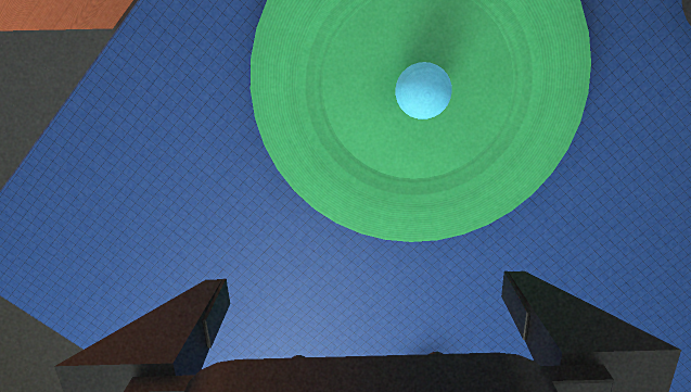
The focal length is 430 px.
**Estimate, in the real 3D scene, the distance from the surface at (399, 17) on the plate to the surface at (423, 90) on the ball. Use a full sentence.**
The vector from the surface at (399, 17) on the plate to the surface at (423, 90) on the ball has a length of 6.7 centimetres.

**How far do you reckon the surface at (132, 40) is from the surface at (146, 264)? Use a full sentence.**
The 3D distance between the surface at (132, 40) and the surface at (146, 264) comes to 20.4 centimetres.

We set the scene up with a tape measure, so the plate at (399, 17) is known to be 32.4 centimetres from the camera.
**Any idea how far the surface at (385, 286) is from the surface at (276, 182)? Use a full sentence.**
The segment joining the surface at (385, 286) and the surface at (276, 182) has a length of 14.5 centimetres.

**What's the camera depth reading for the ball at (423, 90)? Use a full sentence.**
The ball at (423, 90) has a depth from the camera of 30.3 centimetres.

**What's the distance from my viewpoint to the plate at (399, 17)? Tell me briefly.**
The plate at (399, 17) is at a depth of 32.4 centimetres.

